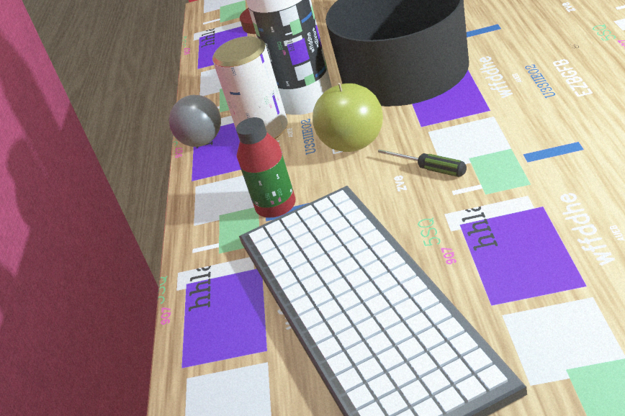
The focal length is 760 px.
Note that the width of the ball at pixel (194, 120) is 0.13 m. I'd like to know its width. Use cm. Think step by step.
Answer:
True span ≈ 13.0 cm (from the question)
Answer: 13.0 cm
